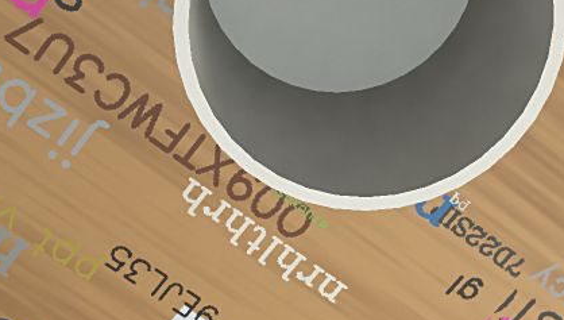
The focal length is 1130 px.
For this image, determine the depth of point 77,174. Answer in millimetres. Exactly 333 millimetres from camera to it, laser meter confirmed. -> 333 millimetres
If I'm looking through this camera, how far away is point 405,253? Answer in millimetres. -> Approximately 345 millimetres
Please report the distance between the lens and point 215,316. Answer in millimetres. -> Approximately 350 millimetres
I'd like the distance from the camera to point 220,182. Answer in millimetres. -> Approximately 335 millimetres
